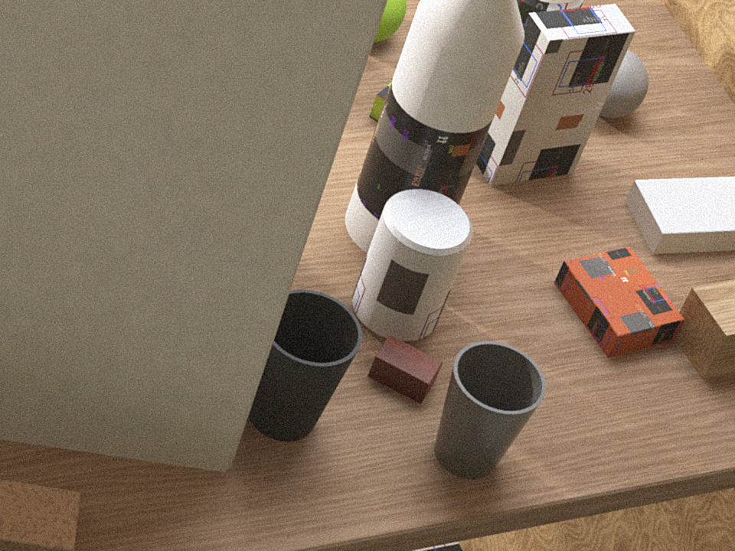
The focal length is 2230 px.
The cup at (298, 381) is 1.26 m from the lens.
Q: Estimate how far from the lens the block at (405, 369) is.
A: 1.35 m.
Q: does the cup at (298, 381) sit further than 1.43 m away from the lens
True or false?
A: false
